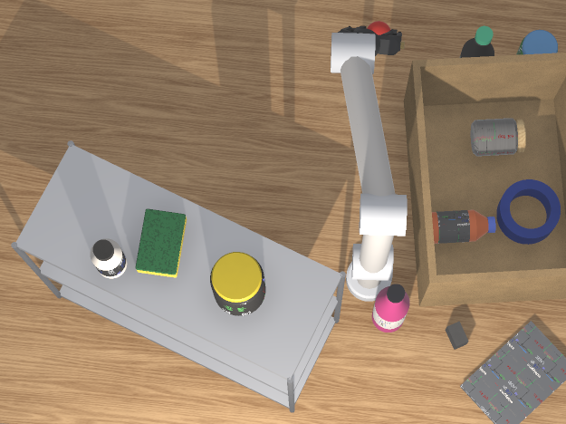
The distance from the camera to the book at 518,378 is 2.5 meters.
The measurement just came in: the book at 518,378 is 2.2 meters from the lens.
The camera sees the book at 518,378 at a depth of 2.2 meters.
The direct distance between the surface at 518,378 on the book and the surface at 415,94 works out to 0.5 meters.
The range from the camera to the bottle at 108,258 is 1.8 meters.
